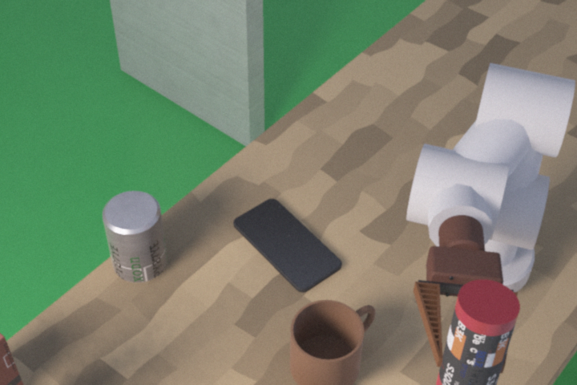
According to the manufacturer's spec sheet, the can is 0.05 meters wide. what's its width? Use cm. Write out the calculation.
Real span ≈ 5.0 cm (as stated)
There's nothing to calculate: the width is 5.0 cm.
